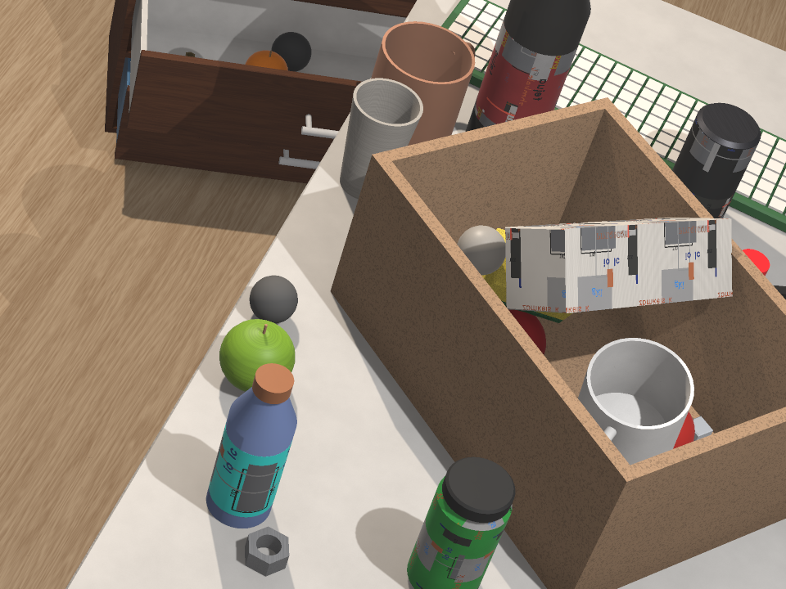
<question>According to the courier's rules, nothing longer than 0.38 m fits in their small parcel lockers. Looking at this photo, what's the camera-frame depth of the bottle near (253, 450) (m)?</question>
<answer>The z-distance from the camera to the bottle near (253, 450) is 1.59 m.</answer>
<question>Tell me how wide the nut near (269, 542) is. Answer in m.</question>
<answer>For the nut near (269, 542), the width is 0.03 m.</answer>
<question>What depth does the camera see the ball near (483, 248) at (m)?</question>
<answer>Relative to the camera, the ball near (483, 248) sits at a depth of 1.76 m.</answer>
